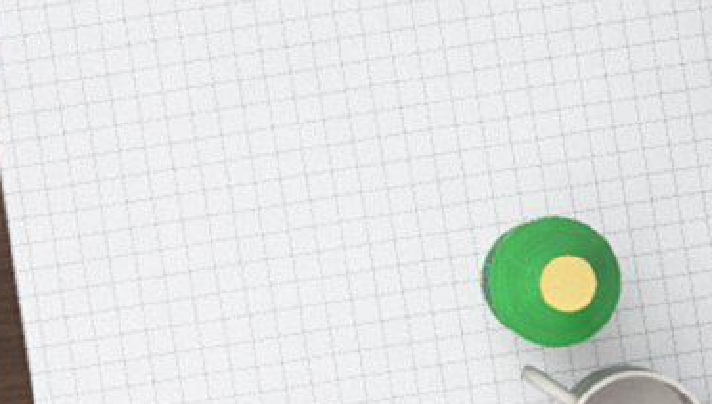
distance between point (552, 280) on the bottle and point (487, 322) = 0.3 meters
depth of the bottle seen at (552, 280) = 1.53 meters
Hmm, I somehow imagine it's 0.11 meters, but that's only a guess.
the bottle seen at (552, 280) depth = 1.53 meters
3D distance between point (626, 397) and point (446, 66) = 0.24 meters
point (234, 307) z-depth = 1.83 meters
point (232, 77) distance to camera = 1.84 meters
